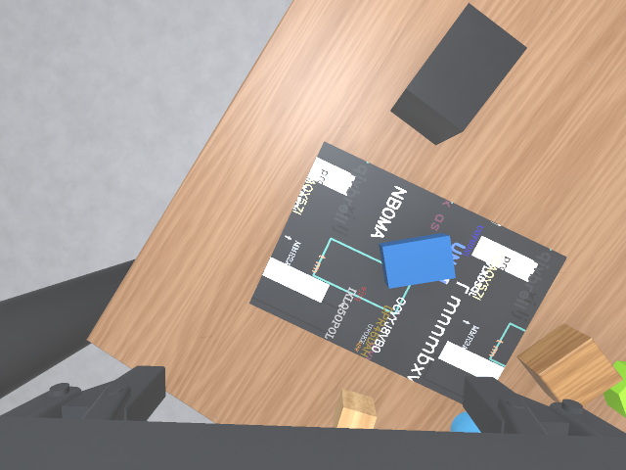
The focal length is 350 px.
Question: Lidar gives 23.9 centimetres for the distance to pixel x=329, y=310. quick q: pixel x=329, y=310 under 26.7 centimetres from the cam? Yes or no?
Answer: Yes

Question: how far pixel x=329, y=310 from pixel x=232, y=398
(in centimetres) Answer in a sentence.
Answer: It comes to 10.2 centimetres.

